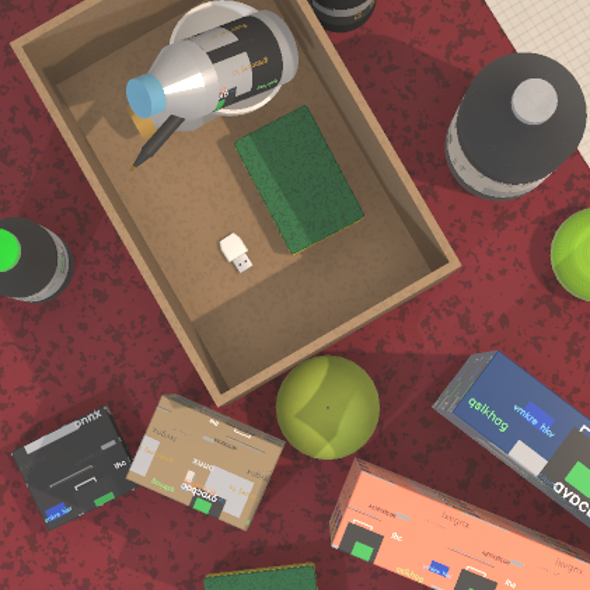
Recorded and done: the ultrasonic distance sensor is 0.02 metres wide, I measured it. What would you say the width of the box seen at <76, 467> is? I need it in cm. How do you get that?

Depth ≈ 180.7 cm
Edge pixels: (30, 491), (125, 444)
Apparent span = √((125 − 30)² + (491 − 444)²) = 106 px
Focal length ≈ 2290 px
Physical span = depth × apparent span / focal length = 180.7 × 106 / 2290 = 8.4 cm
